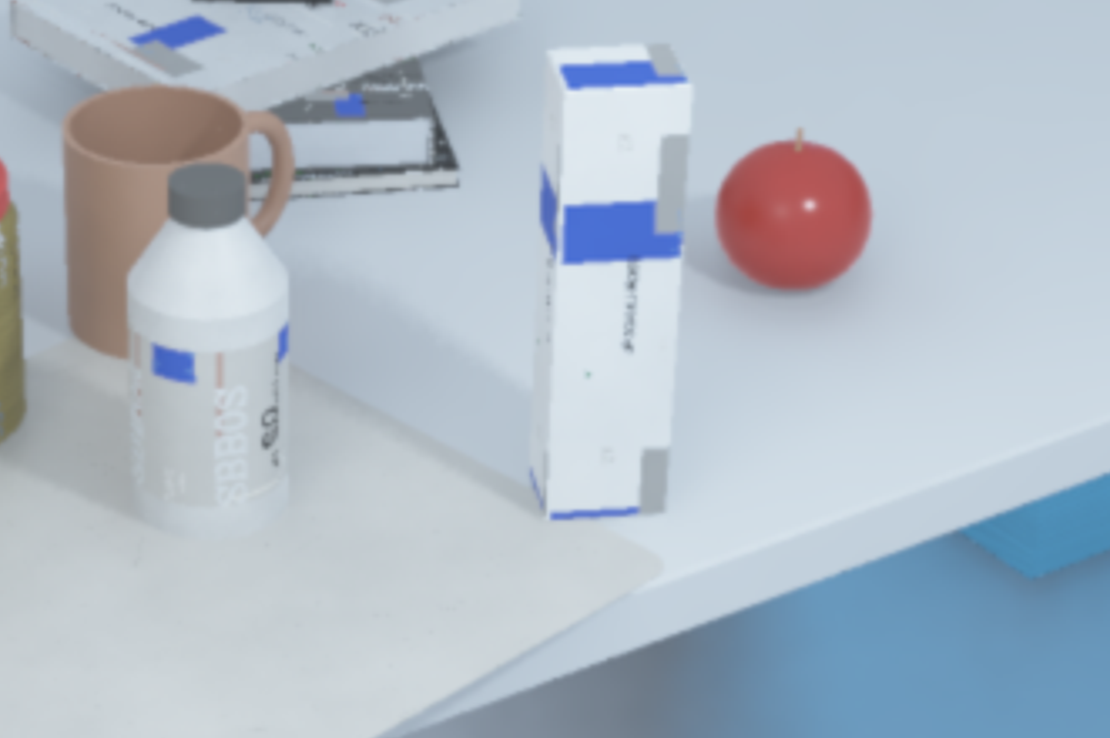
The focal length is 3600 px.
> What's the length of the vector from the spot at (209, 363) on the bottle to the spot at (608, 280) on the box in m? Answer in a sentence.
From the spot at (209, 363) on the bottle to the spot at (608, 280) on the box it is 0.15m.
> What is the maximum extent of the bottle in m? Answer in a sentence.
The true length of the bottle, not its pixel size, is 0.15m.
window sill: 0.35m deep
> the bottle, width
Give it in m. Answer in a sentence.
Width-wise, the bottle comes in at 0.06m.
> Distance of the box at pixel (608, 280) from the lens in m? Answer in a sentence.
In camera coordinates, the box at pixel (608, 280) has a depth of 1.36m.
